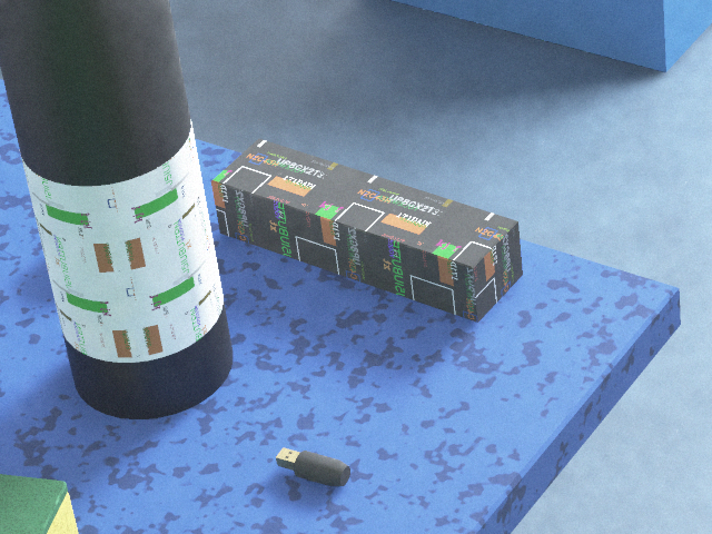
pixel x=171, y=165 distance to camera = 4.2 ft
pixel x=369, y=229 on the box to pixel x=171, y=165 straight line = 0.5 ft
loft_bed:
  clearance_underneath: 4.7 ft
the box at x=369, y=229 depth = 4.6 ft
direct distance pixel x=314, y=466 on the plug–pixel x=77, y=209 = 0.6 ft
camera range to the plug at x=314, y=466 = 4.2 ft
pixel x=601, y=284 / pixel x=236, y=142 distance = 4.4 ft
